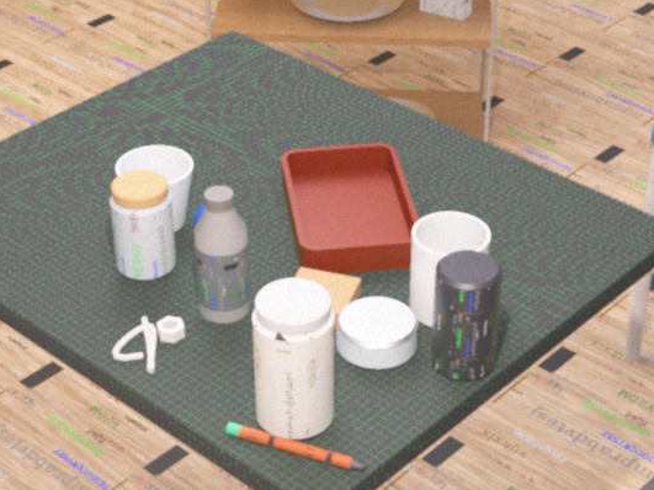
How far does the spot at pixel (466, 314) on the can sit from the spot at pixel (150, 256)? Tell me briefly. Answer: I'd say 1.2 feet.
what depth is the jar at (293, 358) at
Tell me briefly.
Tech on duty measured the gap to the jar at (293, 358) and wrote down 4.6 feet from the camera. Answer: That's 4.6 feet.
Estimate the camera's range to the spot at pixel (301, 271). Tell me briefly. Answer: That's 5.4 feet.
